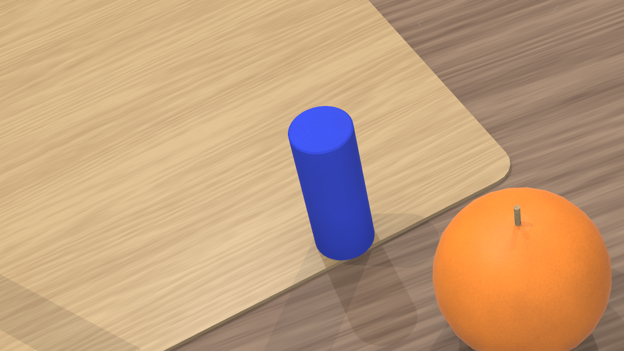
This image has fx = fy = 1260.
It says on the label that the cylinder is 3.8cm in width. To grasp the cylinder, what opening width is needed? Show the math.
Physical span ≈ 3.8 cm (your figure)
Answer: 3.8 cm
